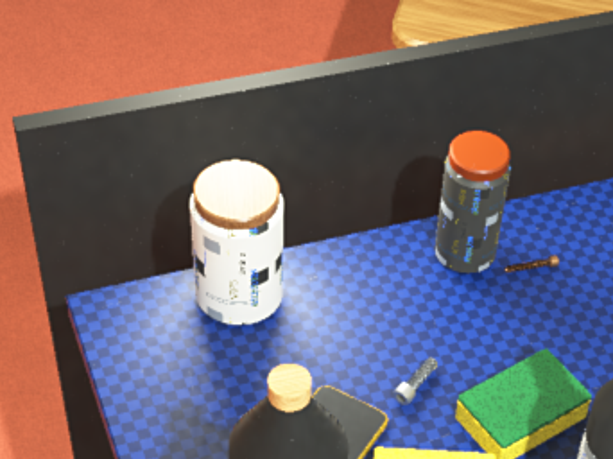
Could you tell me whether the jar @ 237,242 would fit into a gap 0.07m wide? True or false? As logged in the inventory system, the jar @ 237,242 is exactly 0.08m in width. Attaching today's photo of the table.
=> False.
